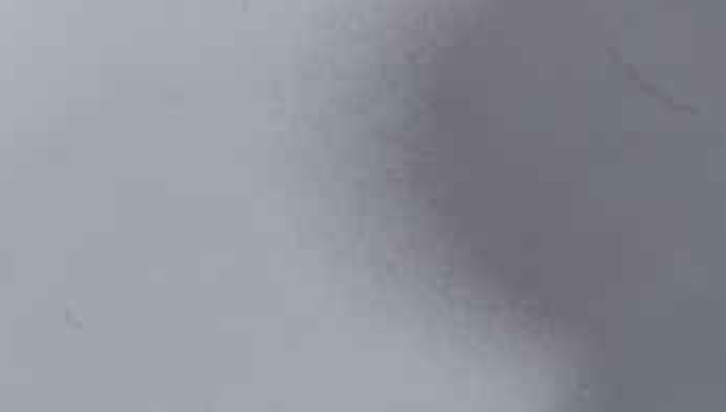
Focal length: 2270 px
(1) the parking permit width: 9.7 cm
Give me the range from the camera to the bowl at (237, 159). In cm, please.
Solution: 27.1 cm
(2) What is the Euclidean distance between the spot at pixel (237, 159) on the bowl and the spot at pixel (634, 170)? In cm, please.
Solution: 4.7 cm
